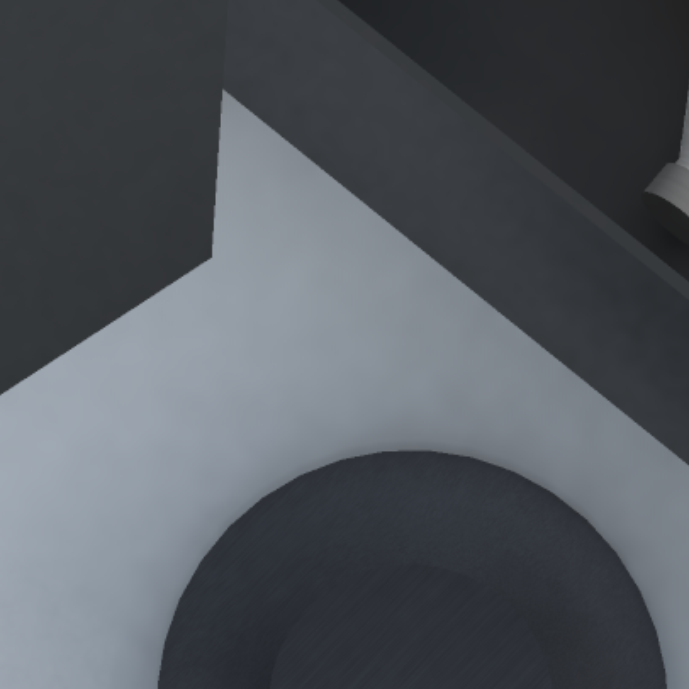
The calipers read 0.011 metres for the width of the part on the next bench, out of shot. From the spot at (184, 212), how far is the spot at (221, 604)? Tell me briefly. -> Just about 0.22 metres.
